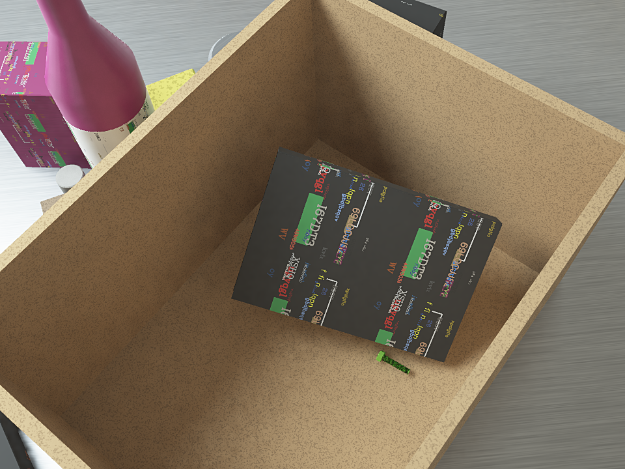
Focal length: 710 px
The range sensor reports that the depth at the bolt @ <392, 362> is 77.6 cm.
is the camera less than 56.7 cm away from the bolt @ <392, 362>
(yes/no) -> no
